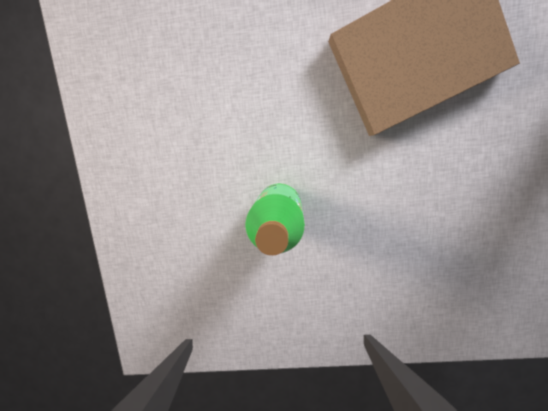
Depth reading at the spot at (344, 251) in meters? about 0.434 metres
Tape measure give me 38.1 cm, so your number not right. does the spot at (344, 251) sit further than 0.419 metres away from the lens no
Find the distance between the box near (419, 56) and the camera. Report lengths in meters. about 0.309 metres
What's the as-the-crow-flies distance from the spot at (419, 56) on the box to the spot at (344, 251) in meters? about 0.239 metres
